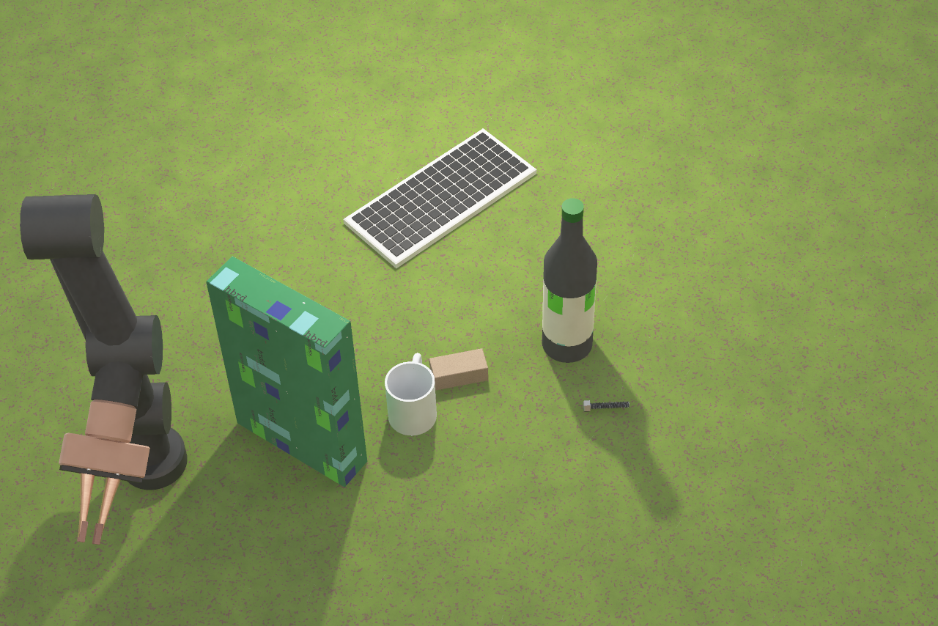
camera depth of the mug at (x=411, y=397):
2.44 metres
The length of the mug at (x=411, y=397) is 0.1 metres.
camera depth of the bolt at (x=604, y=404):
2.32 metres
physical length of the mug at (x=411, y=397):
0.1 metres
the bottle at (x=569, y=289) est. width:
0.07 metres
